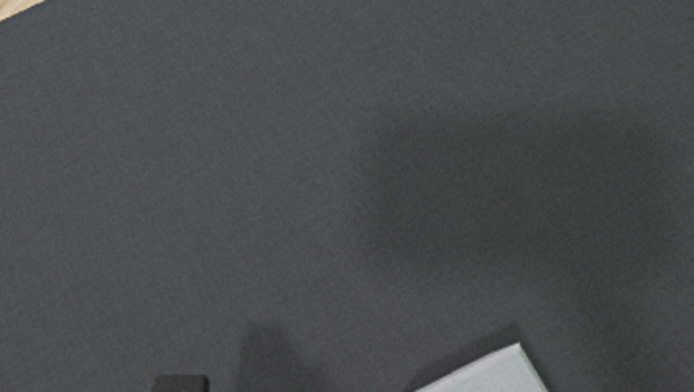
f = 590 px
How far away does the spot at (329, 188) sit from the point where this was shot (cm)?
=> 18.6 cm
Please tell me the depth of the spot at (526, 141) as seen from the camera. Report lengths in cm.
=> 19.4 cm
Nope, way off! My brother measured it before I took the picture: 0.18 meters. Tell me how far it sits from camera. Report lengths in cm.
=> 18 cm
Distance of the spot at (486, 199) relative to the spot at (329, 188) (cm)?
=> 4.4 cm
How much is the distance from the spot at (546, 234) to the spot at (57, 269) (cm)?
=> 13.6 cm
